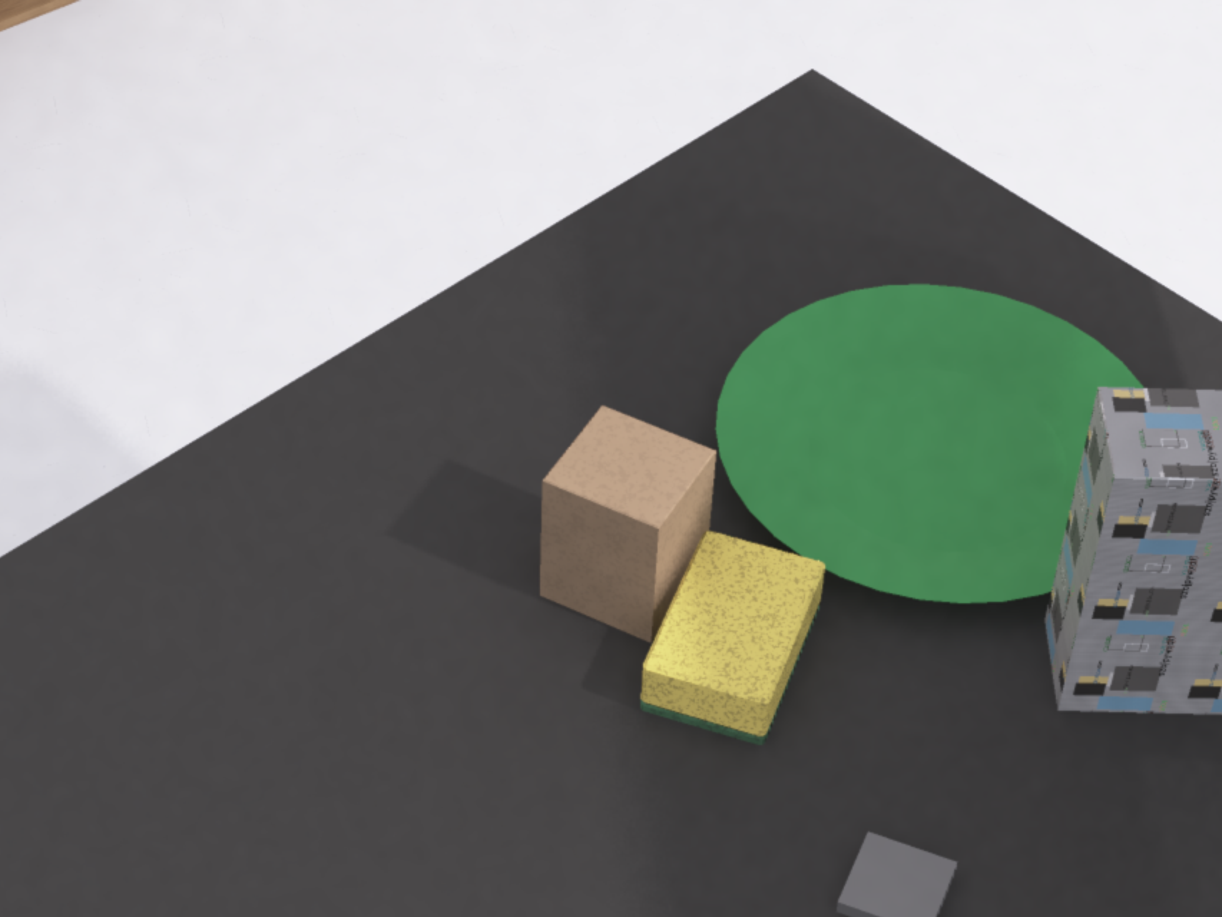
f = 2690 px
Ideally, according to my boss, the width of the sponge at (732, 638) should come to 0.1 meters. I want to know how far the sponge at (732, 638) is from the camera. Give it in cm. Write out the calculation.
True size ~ 7.0 cm
Edges: (668, 610), (797, 662)
Apparent size = sqrt((797 - 668)**2 + (662 - 610)**2) = 139 px
Depth = focal length * true size / apparent size = 2690 * 7.0 / 139 = 135.5 cm
